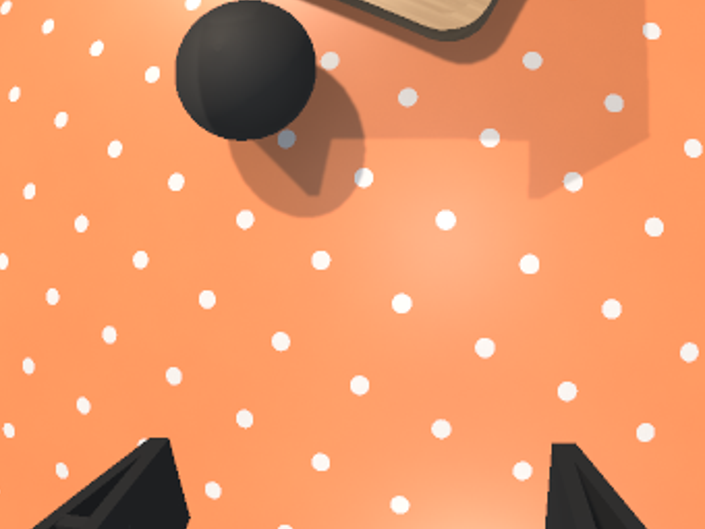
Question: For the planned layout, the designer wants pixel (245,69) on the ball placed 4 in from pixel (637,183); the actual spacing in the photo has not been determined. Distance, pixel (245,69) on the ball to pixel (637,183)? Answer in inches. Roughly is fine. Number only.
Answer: 5

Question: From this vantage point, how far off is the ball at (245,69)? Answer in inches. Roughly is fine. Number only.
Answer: 7

